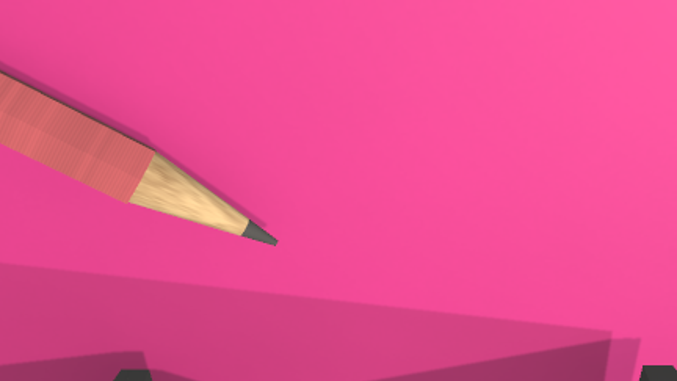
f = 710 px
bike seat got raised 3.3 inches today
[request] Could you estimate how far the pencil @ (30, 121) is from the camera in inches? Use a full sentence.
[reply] The pencil @ (30, 121) is at a depth of 3.2 inches.
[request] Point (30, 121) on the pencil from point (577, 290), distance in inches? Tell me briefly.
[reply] Straight-line distance, point (30, 121) on the pencil to point (577, 290): 3 inches.
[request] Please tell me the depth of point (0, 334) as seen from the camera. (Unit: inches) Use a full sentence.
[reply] Seen from the camera, point (0, 334) lies at a depth of 4.3 inches.
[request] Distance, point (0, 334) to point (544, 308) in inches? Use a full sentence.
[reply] In the real scene, point (0, 334) and point (544, 308) are separated by 3.2 inches, point to point.
